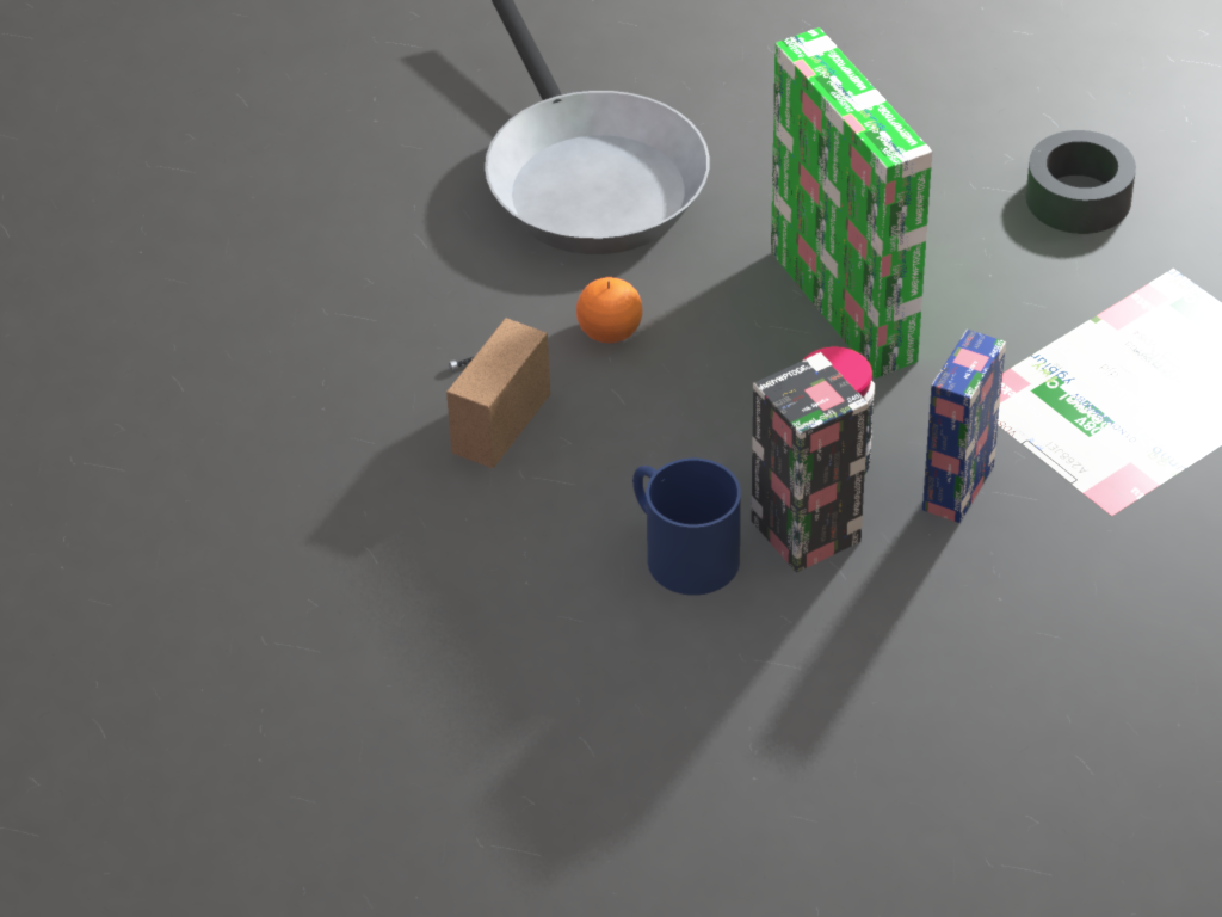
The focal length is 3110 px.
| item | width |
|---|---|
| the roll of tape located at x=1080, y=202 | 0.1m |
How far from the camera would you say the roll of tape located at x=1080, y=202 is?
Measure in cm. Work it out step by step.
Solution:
Actual size ≈ 10.0 cm (as stated)
Edge pixels: (1028, 175), (1132, 188)
Size in pixels = √((1132 - 1028)² + (188 - 175)²) = 105 px
Depth = focal length × actual size / size in pixels = 3110 × 10.0 / 105 = 296.2 cm
